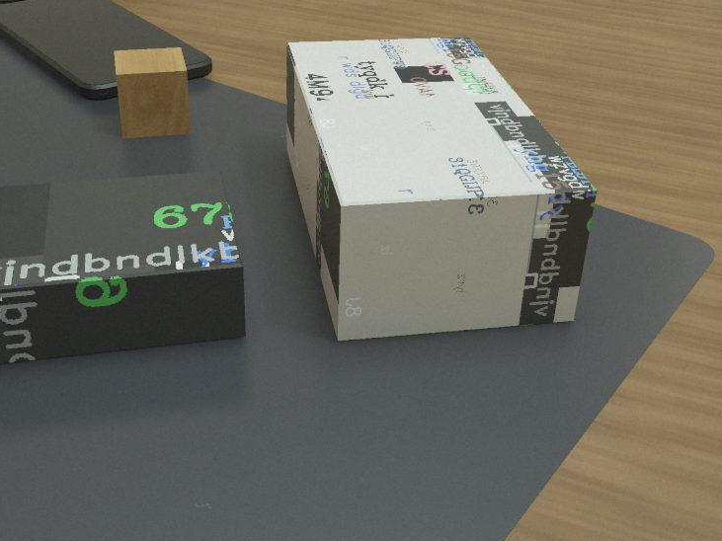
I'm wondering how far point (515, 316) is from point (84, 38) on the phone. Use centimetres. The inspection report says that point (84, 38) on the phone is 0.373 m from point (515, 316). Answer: 37.3 cm
